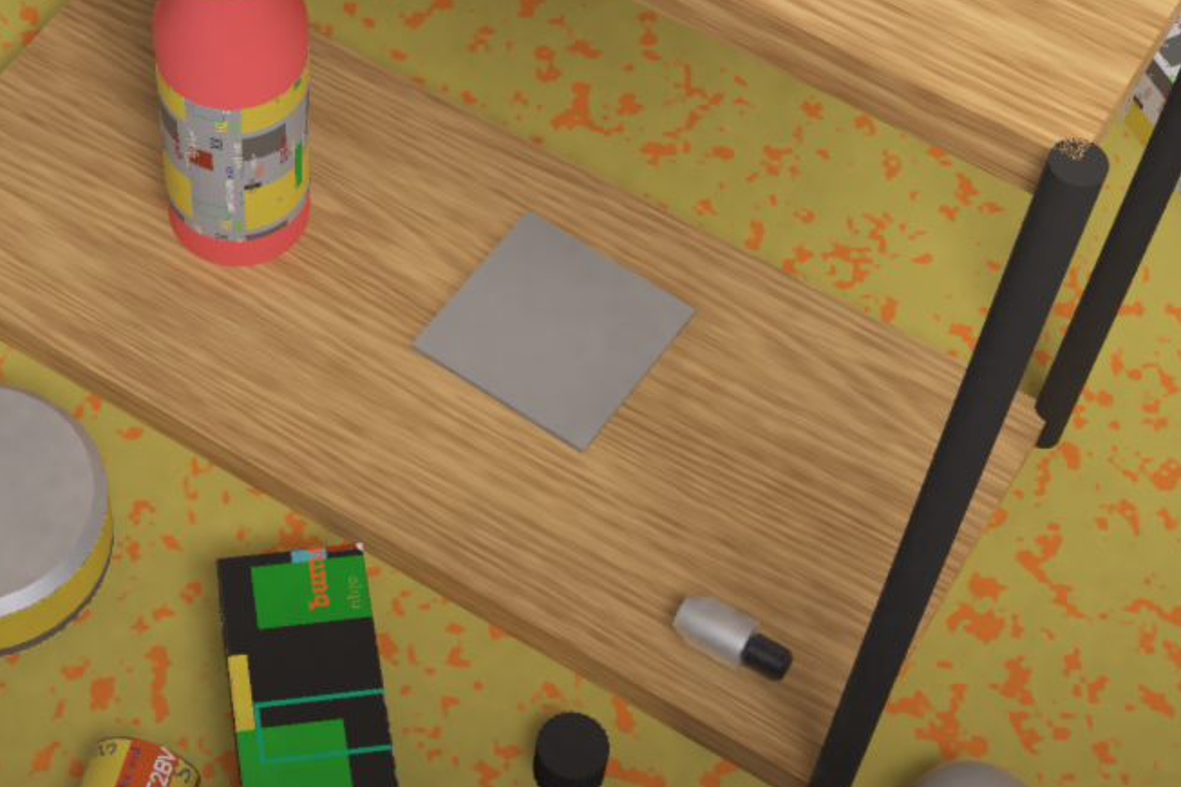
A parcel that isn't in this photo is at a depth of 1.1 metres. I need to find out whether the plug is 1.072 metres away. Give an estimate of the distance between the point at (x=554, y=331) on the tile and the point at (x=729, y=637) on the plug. Looks like 0.127 metres.
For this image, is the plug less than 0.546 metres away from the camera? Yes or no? No.
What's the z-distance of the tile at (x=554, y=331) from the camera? I'd estimate 0.858 metres.
